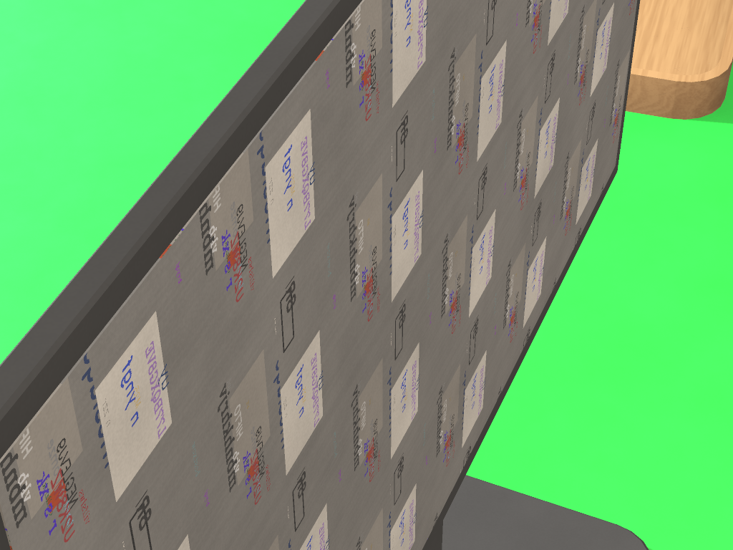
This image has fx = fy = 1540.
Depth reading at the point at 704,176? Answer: 1 metre
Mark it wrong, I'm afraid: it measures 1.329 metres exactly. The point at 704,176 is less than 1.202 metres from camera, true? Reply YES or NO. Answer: NO
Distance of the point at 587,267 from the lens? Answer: 1.246 metres
